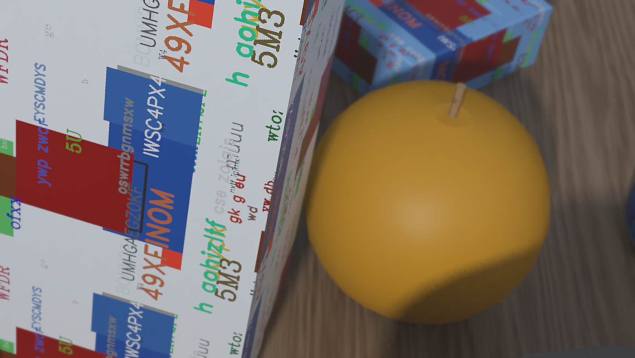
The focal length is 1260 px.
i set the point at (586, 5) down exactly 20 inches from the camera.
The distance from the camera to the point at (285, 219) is 12.4 inches.
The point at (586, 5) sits 20 inches from the camera.
